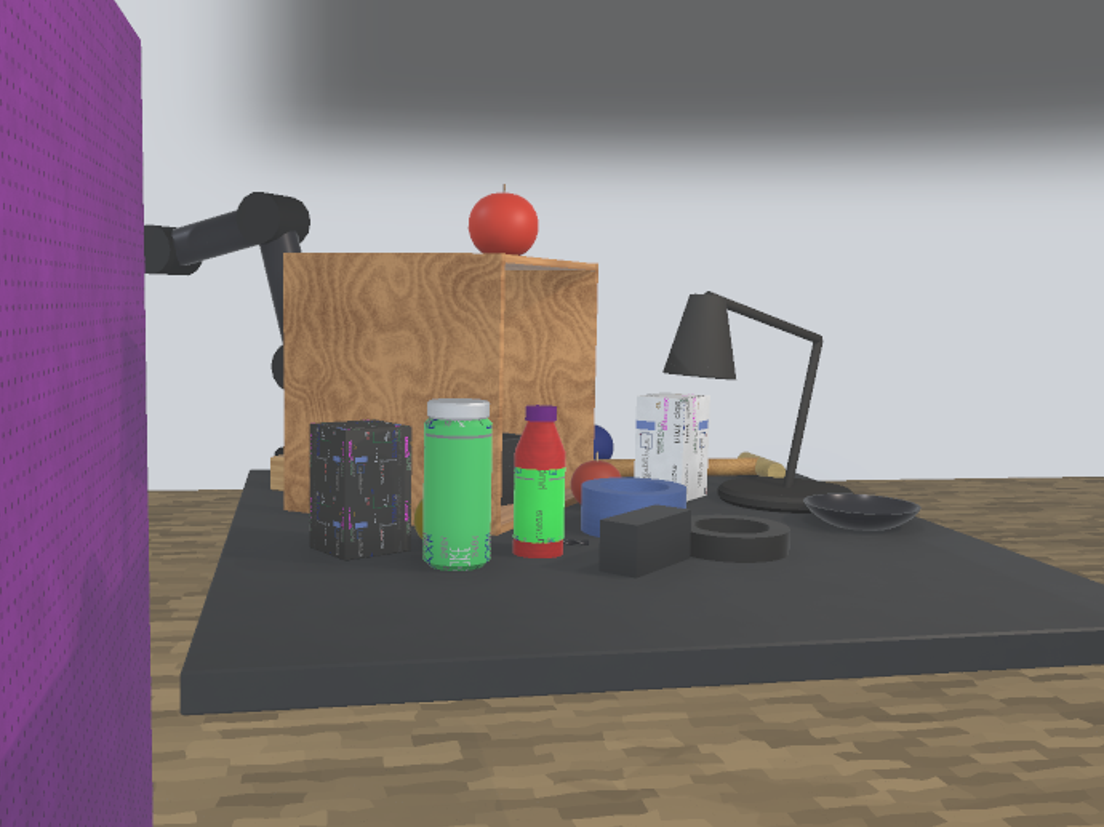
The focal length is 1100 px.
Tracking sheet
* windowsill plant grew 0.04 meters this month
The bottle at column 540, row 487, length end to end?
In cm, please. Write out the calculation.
Depth: about 103.8 cm
Edge pixels: (539, 405), (539, 557)
Apparent span = 557 - 405 = 152 px
True span = depth * apparent span / focal length = 103.8 * 152 / 1100 = 14.3 cm
